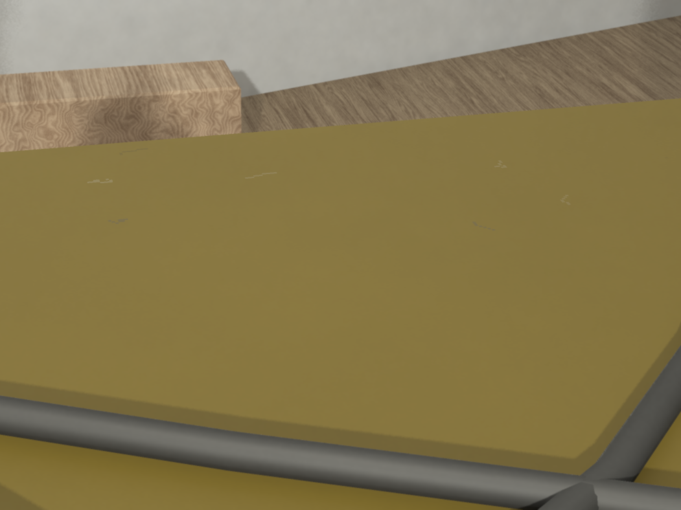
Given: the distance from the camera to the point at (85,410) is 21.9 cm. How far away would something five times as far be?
109.5 cm

